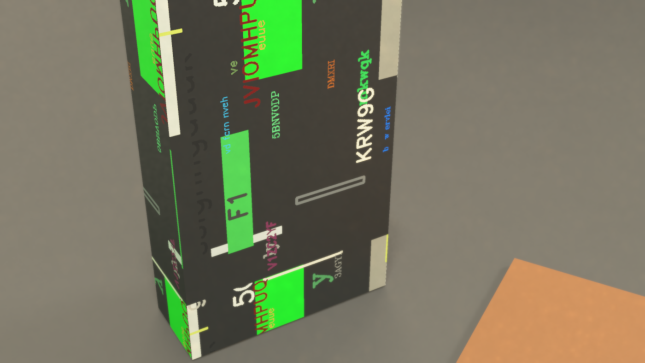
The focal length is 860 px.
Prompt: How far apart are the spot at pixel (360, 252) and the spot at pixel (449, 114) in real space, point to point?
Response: 18.7 cm.

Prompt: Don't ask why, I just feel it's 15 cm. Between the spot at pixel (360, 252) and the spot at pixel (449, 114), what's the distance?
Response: 18.7 cm.

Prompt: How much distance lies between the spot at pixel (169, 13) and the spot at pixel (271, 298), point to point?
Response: 13.4 cm.

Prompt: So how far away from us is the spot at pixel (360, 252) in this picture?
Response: 36.7 cm.

